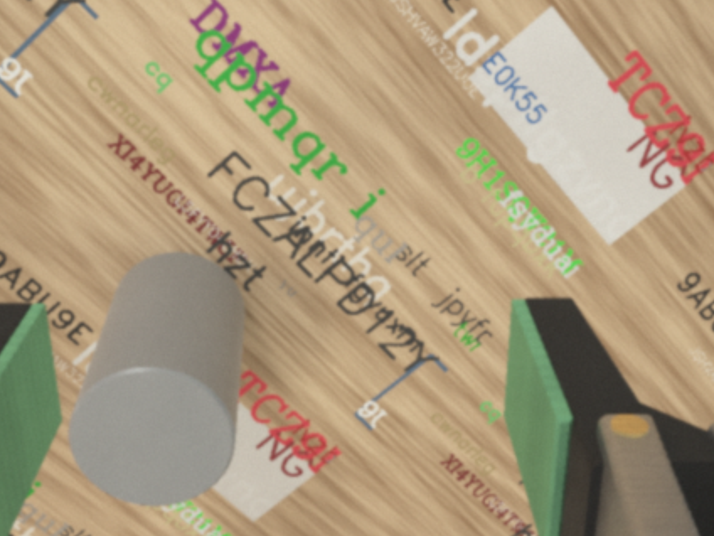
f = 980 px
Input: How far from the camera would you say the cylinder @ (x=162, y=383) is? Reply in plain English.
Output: Close to 25.1 cm.
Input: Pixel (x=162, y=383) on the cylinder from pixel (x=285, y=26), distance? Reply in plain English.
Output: ~11.3 cm
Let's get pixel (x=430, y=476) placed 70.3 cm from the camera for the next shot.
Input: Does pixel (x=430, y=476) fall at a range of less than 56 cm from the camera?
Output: yes
